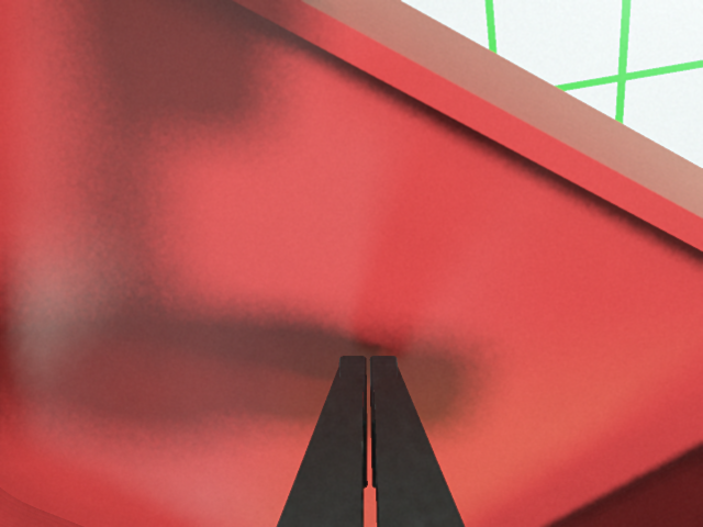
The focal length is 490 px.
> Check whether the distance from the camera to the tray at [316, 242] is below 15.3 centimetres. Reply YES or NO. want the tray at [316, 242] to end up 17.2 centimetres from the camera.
YES
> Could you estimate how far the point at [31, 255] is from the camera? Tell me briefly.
Around 14.3 centimetres.
